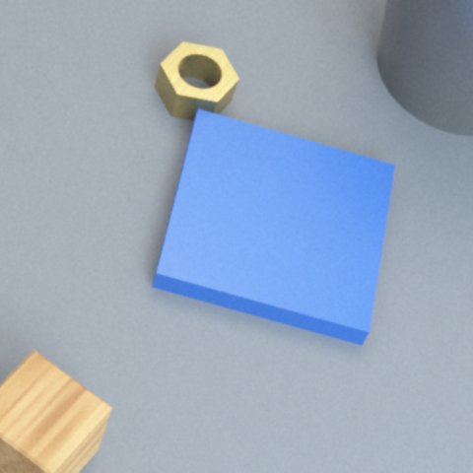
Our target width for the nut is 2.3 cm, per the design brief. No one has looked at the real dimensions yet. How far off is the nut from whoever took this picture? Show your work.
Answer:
Actual size ~ 2.9 cm
Opposite edges: (157, 75), (234, 90)
Apparent size = sqrt((234 - 157)**2 + (90 - 75)**2) = 78 px
Focal length ~ 1680 px
Distance from the camera = focal length * actual size / apparent size = 1680 * 2.9 / 78 = 62.5 cm
